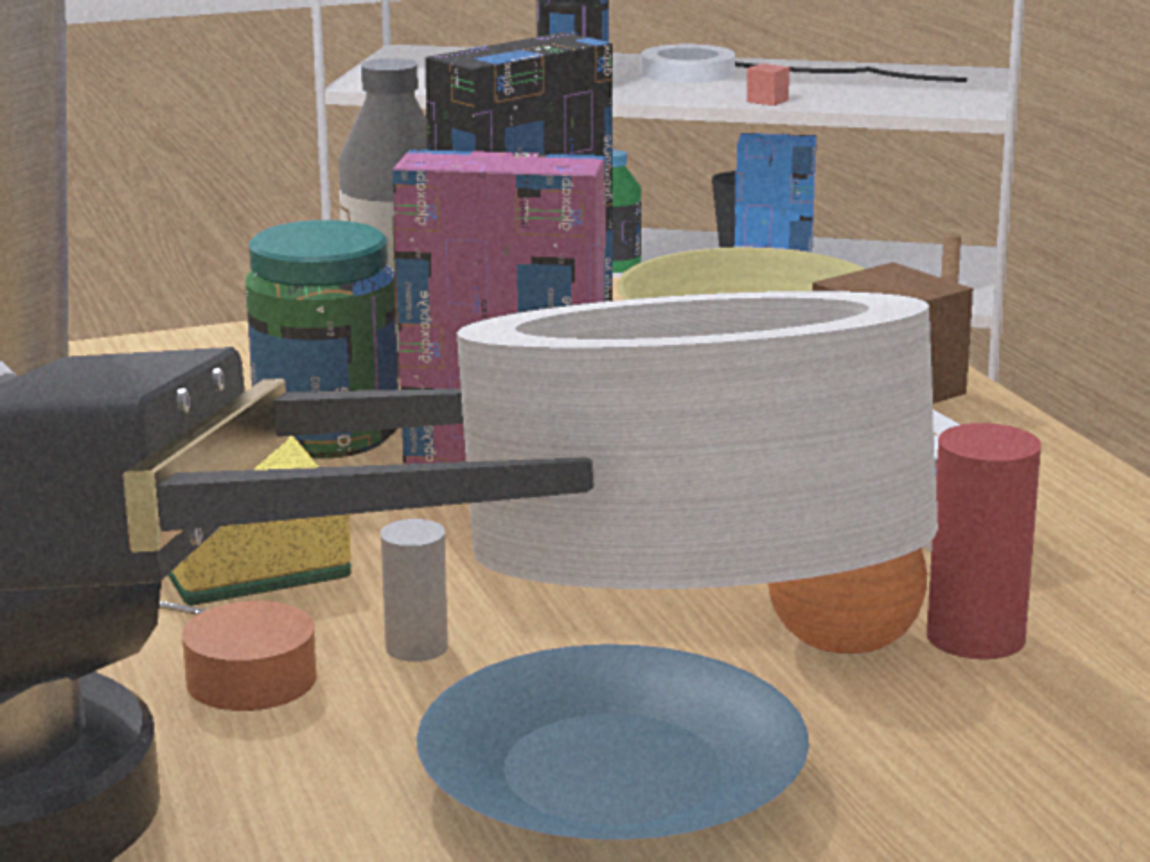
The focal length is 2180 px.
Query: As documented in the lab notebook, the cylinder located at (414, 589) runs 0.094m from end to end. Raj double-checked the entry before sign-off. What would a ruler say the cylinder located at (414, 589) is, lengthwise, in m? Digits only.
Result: 0.094
